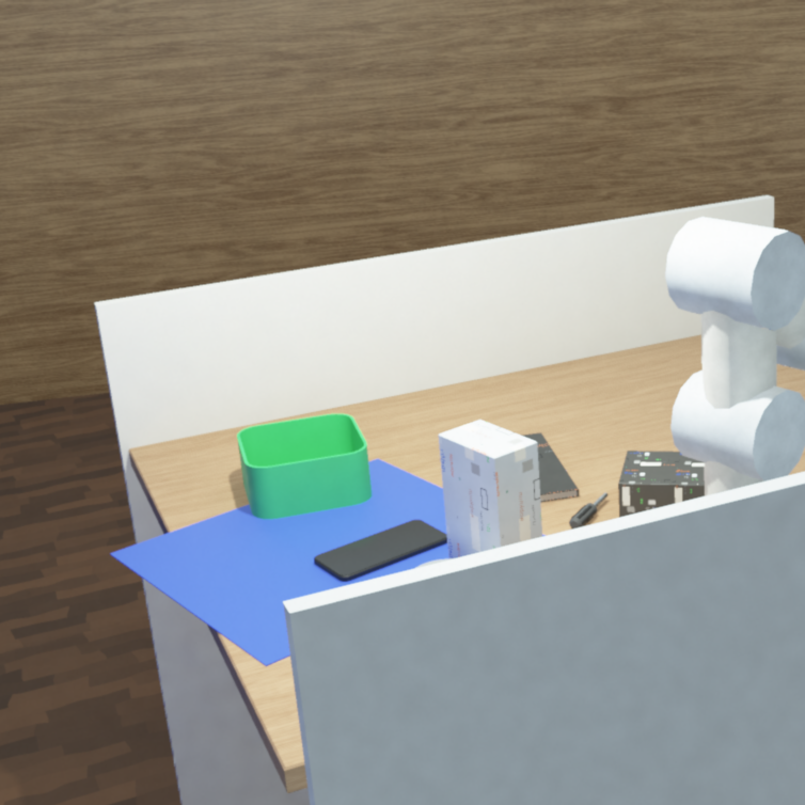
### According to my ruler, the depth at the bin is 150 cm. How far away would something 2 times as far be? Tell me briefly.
Going by the figure you gave, it's 300 cm.

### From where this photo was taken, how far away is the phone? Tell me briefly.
141 cm from the camera.

